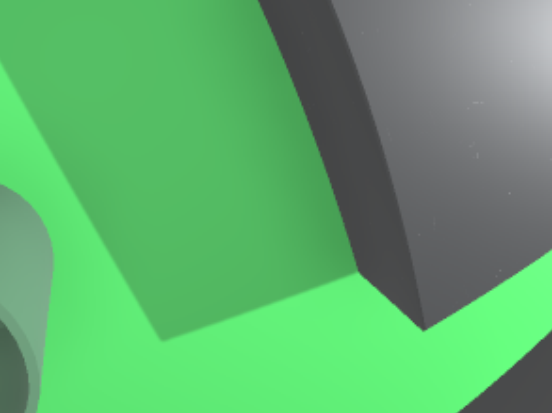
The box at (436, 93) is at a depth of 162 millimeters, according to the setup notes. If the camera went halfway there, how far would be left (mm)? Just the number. 81
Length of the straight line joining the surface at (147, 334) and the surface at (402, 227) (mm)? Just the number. 118
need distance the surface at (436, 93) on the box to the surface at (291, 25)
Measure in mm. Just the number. 54
